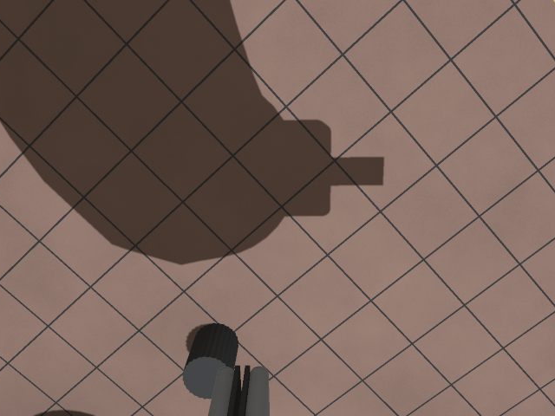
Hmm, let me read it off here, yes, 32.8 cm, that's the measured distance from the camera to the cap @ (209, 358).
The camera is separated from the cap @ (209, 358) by 32.8 cm.
